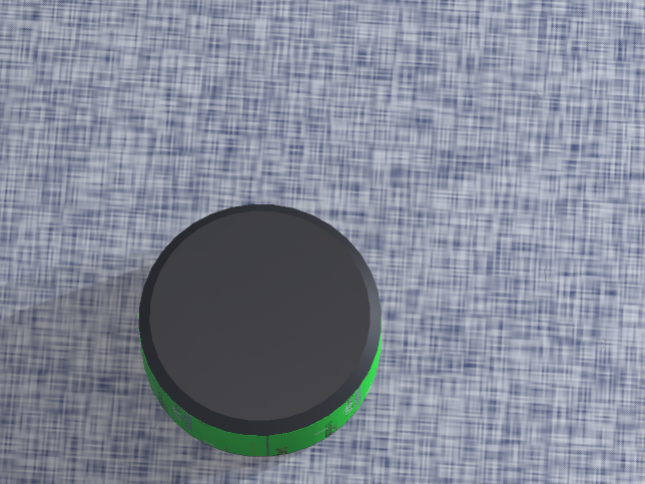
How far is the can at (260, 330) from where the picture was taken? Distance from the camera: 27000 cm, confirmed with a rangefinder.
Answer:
It looks closer to 144 cm, so I'd double-check that 27000 cm.
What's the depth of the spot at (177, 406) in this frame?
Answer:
Approximately 144 cm.
